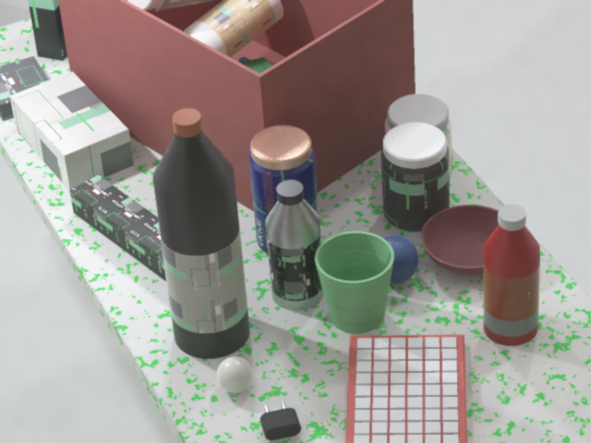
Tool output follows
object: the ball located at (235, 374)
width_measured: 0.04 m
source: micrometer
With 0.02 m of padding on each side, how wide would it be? 0.08 m
